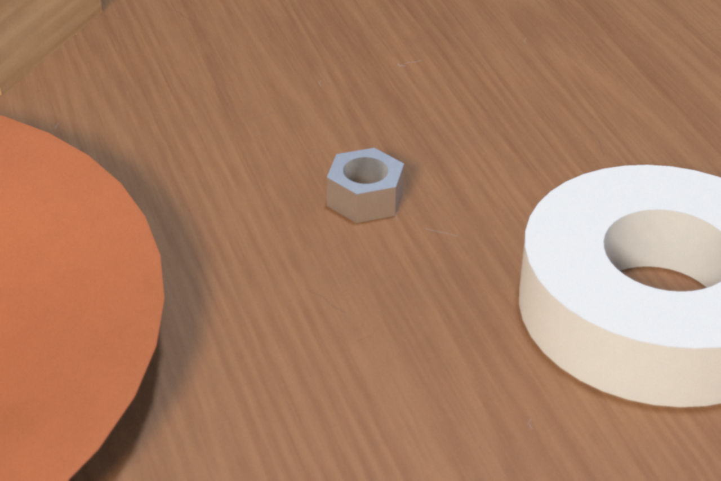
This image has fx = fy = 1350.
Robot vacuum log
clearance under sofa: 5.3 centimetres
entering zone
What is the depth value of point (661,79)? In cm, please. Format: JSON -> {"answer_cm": 42.8}
